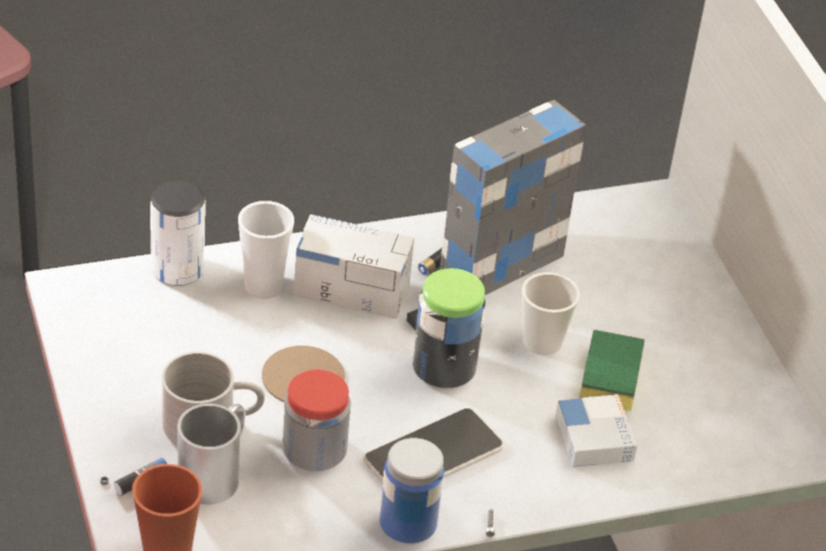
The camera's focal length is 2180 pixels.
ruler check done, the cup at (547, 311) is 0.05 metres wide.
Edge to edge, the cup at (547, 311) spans 0.05 metres.
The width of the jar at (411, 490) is 0.05 metres.
